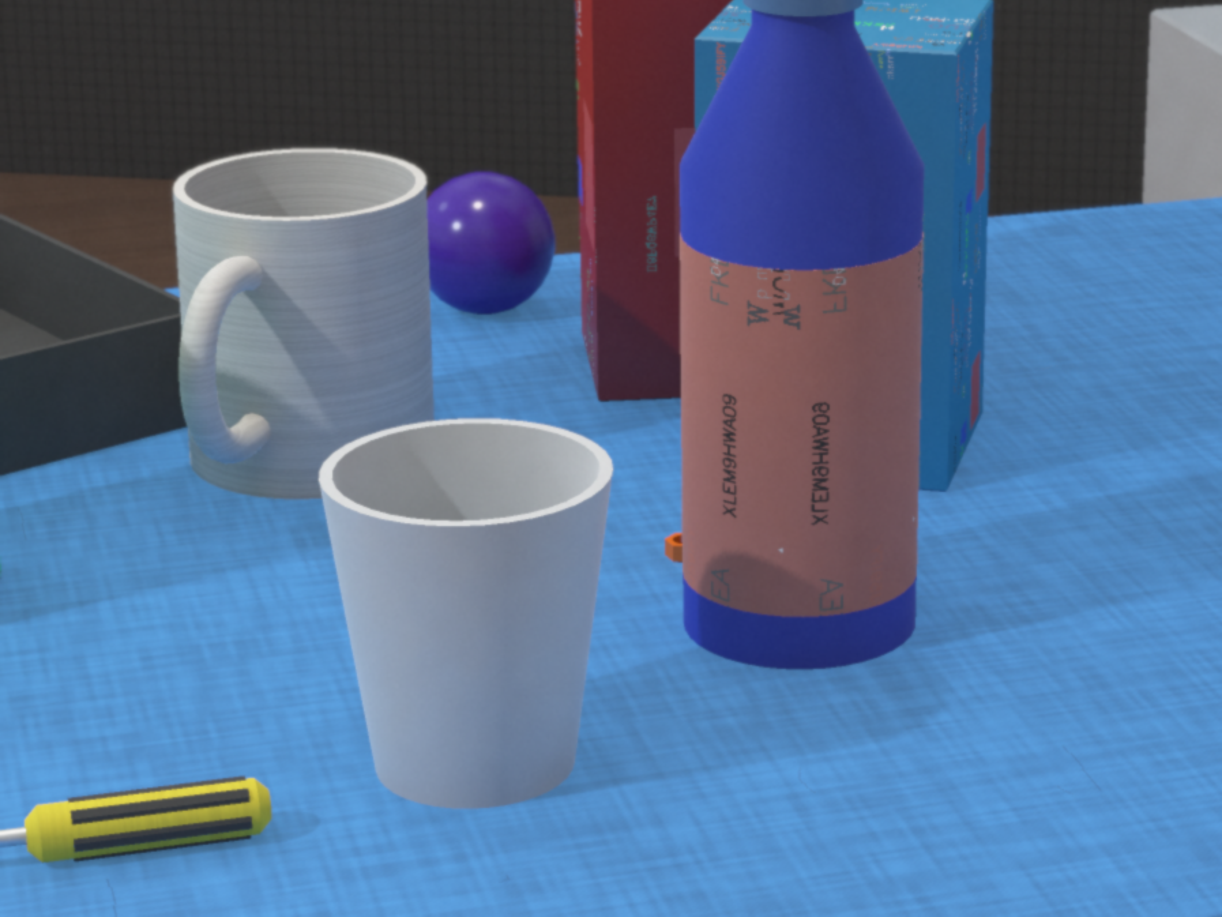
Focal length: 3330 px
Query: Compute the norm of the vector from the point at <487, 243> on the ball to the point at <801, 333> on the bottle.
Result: It comes to 290 millimetres.
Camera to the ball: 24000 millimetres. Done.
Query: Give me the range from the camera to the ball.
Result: It looks closer to 1097 millimetres, so I'd double-check that 24000 millimetres.
